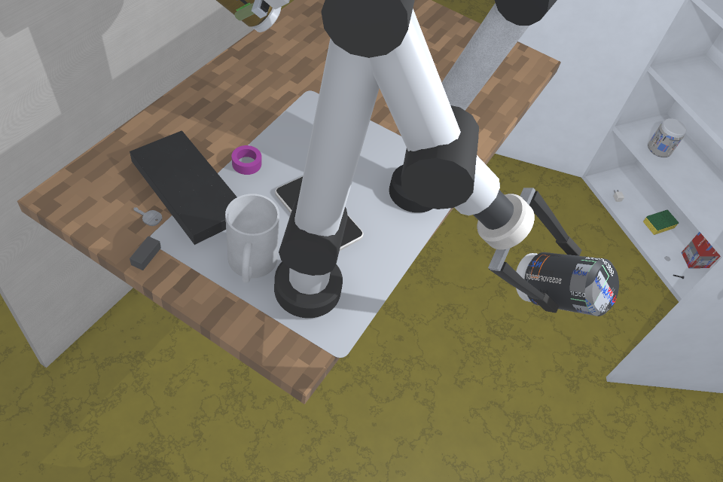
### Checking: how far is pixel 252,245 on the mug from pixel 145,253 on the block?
~16.7 centimeters.

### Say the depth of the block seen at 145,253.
~95.7 centimeters.

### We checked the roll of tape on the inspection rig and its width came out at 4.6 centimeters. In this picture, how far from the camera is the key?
~100.9 centimeters.

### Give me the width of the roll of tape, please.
4.6 centimeters.

